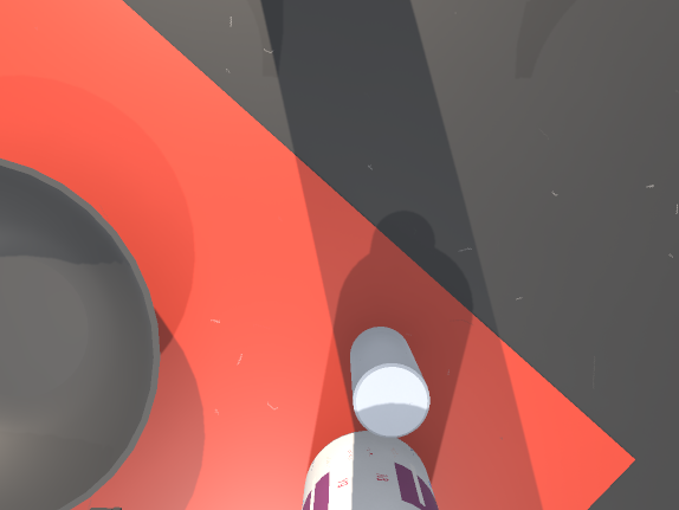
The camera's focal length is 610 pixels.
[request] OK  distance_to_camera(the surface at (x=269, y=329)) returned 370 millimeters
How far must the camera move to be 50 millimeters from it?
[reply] 320 millimeters
